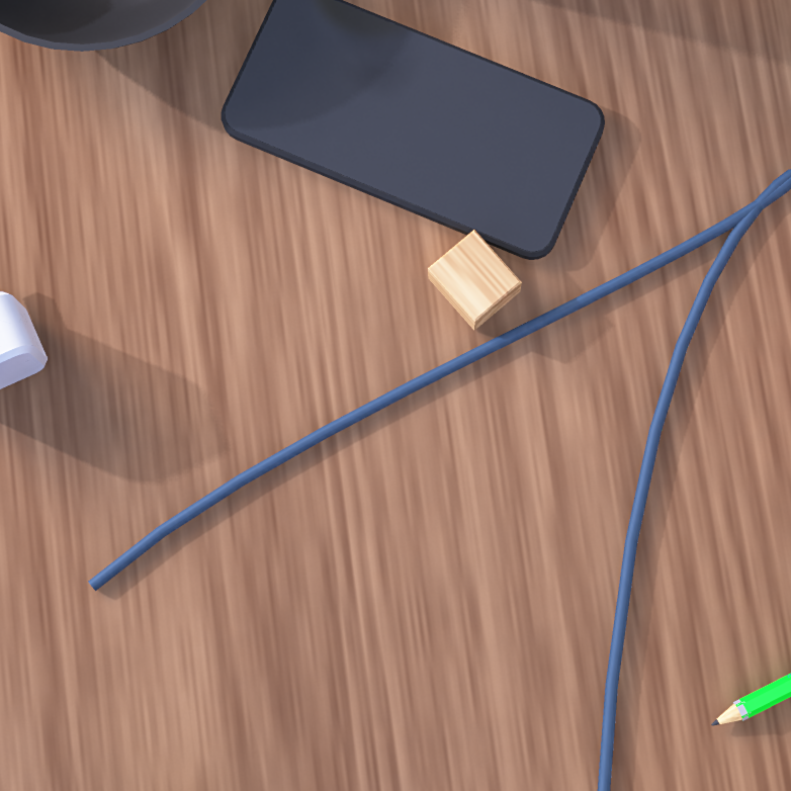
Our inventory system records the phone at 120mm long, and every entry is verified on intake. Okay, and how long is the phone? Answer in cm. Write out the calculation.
Real span = 12.0 cm, as given
There's nothing to calculate: the length is 12.0 cm.
